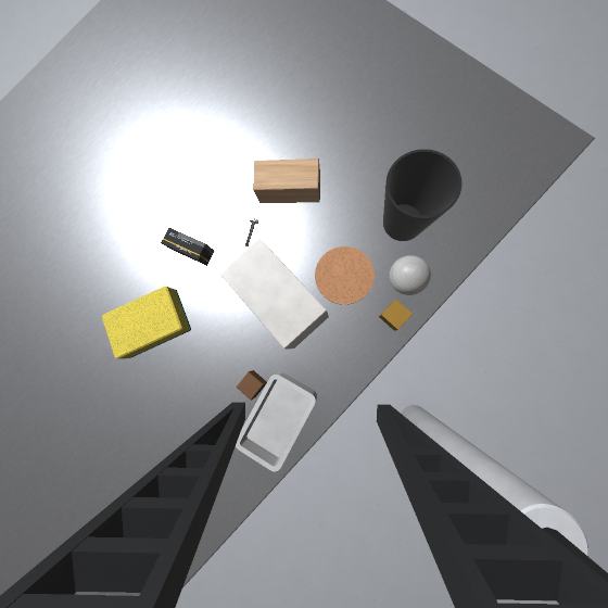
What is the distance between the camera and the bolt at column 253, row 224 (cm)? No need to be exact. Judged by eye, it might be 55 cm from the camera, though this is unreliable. About 48 cm
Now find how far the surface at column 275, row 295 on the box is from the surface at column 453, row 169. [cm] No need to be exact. About 25 cm
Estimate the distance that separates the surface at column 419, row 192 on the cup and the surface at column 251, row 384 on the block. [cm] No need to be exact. About 35 cm
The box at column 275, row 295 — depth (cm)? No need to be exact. About 38 cm
